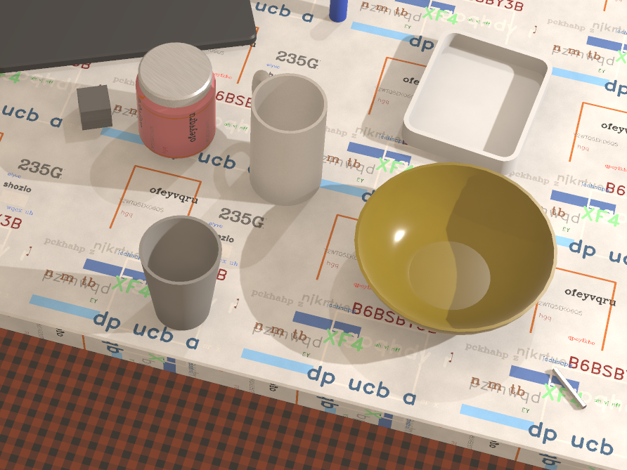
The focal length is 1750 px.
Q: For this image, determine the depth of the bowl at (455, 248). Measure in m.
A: 1.63
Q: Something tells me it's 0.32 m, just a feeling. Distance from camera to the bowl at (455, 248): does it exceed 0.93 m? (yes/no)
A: Yes.
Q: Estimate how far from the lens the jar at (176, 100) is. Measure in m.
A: 1.6
